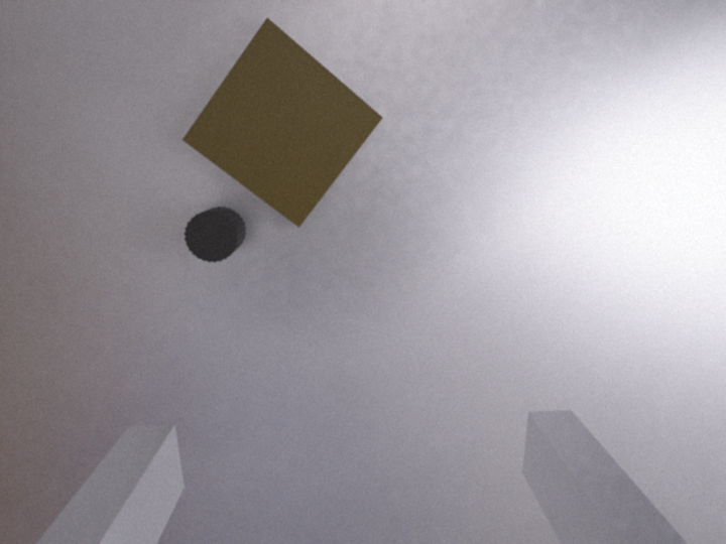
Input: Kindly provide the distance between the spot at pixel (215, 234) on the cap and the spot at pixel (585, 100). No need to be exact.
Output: 18 centimetres
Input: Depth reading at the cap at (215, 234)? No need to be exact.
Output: 18 centimetres
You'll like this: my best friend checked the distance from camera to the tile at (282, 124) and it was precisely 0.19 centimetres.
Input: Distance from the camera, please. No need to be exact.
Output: Roughly 18 centimetres. The 0.19 centimetres figure must have the wrong number or unit.
